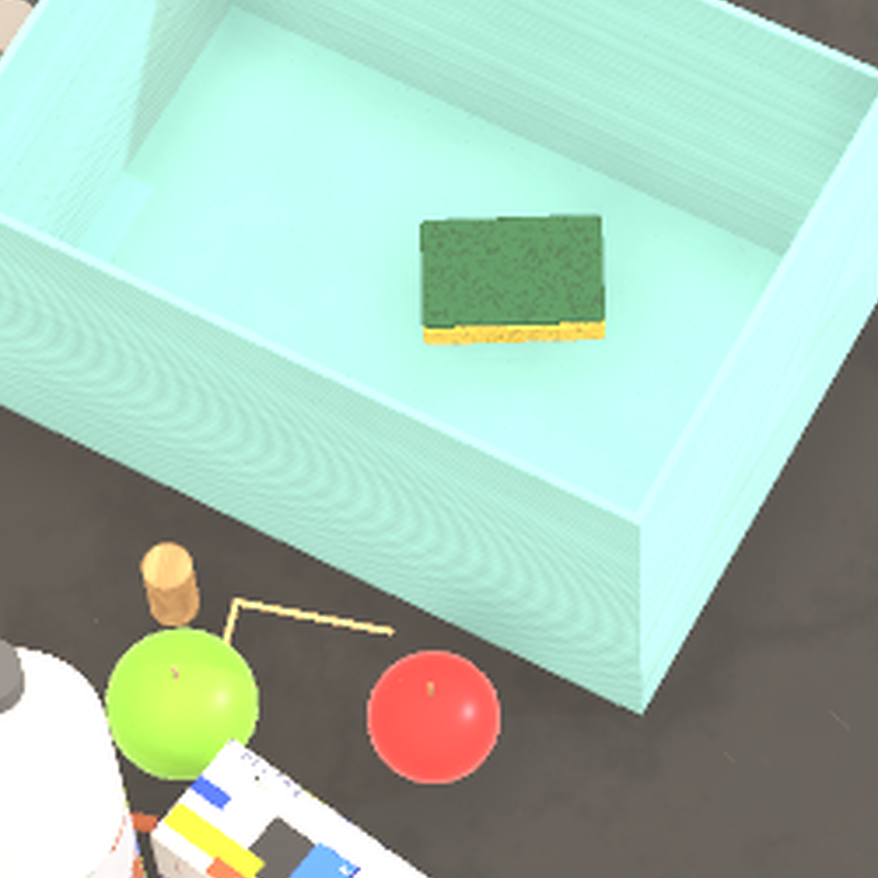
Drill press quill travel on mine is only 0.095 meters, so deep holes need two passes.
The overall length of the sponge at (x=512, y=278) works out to 0.09 meters.
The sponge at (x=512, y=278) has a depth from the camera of 2.61 meters.
